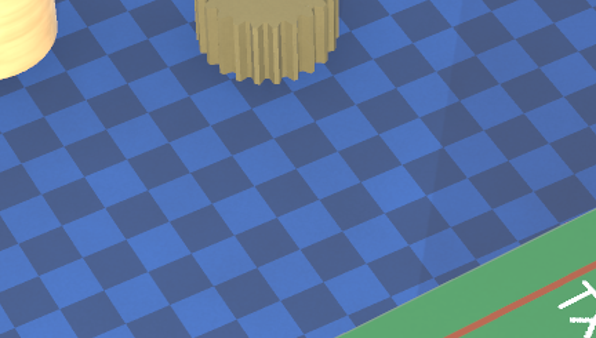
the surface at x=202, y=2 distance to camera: 70.7 centimetres.
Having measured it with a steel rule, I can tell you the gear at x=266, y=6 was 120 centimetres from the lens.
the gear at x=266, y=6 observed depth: 120 centimetres.
